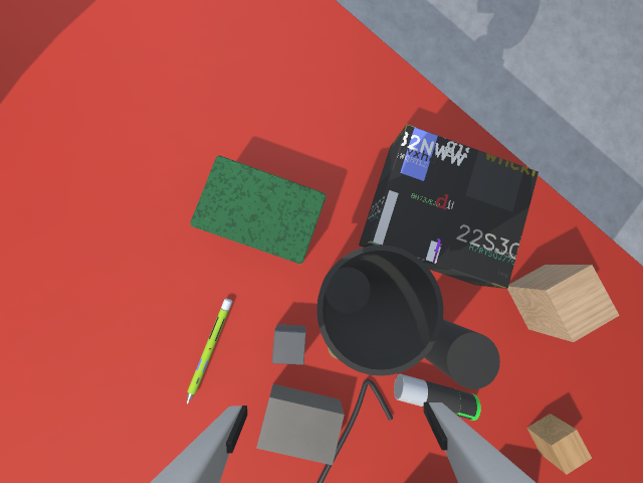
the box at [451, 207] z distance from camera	23.1cm
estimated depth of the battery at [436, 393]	24.5cm
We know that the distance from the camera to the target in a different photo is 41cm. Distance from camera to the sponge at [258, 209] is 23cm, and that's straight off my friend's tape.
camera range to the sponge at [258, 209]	23cm
